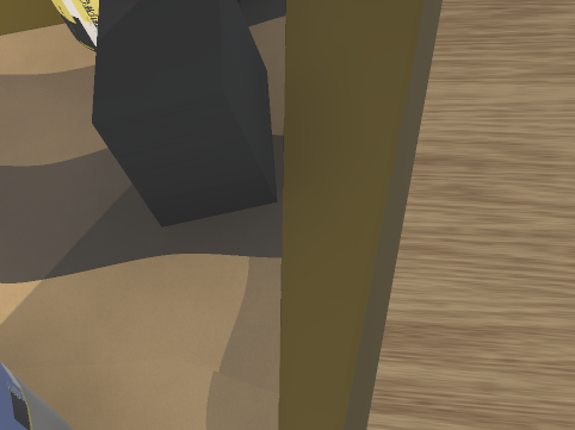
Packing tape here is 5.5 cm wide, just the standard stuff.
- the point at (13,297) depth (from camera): 37 cm
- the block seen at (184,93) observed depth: 32 cm
